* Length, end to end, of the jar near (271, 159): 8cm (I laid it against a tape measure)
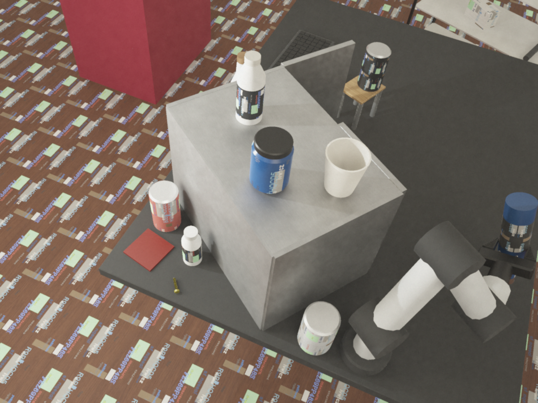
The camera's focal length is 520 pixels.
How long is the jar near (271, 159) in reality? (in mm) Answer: 80 mm
